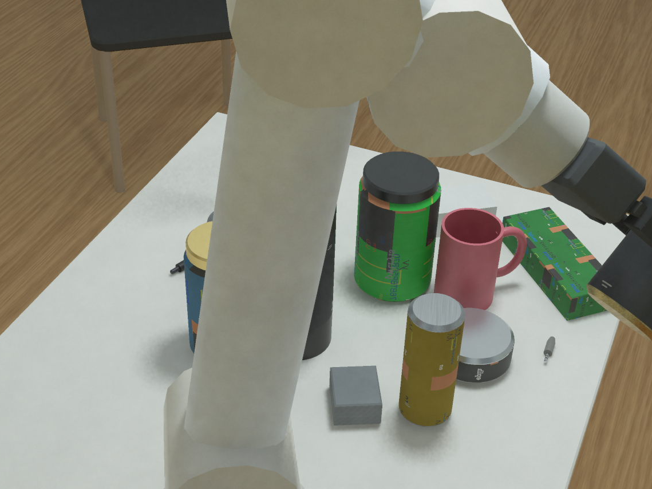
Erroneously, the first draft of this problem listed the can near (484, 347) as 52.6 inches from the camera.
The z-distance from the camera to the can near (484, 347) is 43.7 inches.
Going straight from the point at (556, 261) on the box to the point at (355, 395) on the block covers 12.2 inches.
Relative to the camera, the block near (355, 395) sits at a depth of 41.7 inches.
